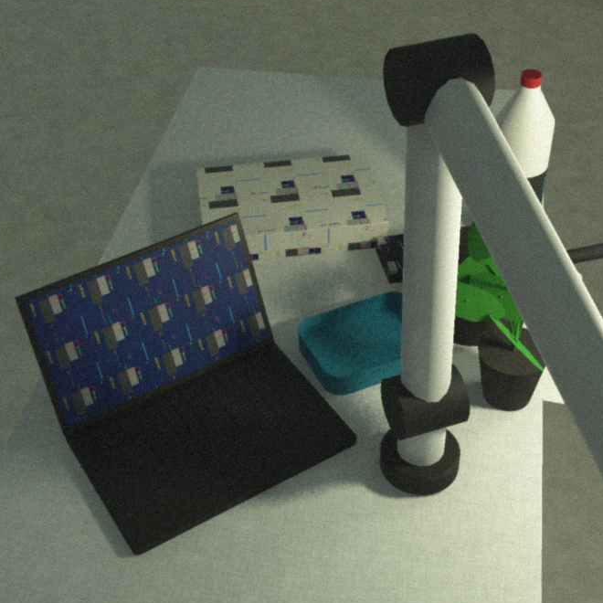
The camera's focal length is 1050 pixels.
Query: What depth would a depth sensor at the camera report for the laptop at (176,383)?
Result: approx. 149.5 centimeters
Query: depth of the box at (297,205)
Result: approx. 174 centimeters
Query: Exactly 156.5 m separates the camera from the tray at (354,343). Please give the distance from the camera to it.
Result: Roughly 156.5 centimeters. The 156.5 m figure must have the wrong number or unit.
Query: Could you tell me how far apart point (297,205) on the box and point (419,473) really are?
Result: approx. 56.9 centimeters
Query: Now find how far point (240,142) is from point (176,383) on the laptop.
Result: approx. 63.7 centimeters
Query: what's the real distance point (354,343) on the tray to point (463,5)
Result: approx. 321.1 centimeters
